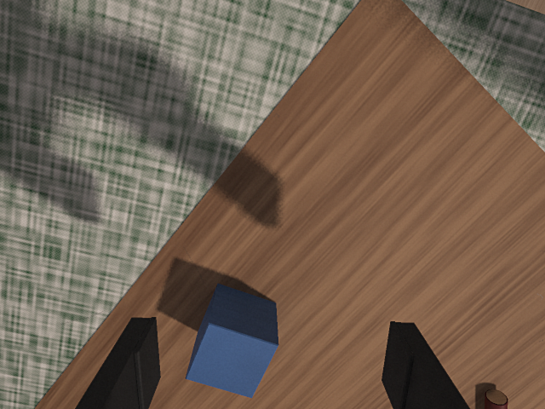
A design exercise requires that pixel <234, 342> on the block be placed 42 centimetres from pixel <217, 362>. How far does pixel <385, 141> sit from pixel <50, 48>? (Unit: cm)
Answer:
13.7
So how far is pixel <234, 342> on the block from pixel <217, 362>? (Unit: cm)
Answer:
1.3
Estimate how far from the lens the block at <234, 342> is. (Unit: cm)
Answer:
14.1
